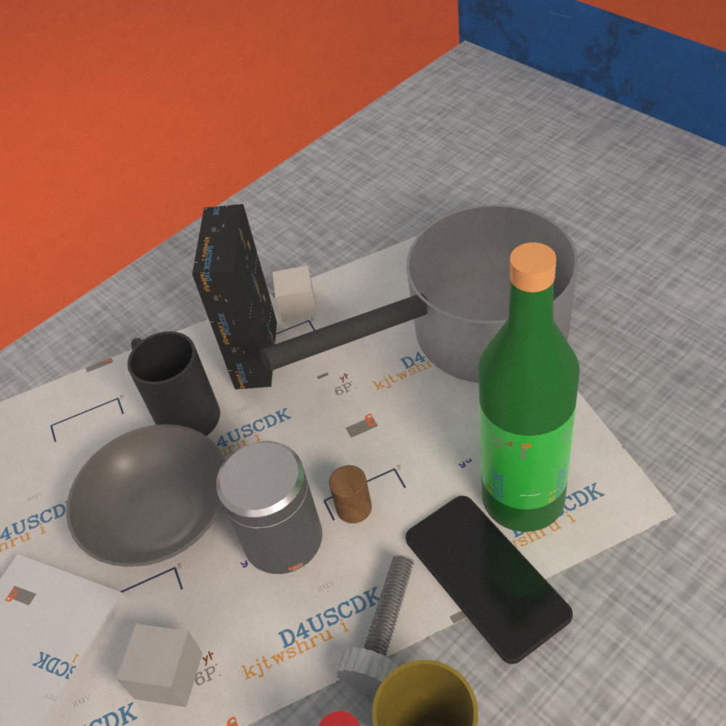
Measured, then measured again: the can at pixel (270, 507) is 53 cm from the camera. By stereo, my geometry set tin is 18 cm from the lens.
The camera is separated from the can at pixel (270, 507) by 53 cm.
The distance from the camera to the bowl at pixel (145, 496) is 64 cm.
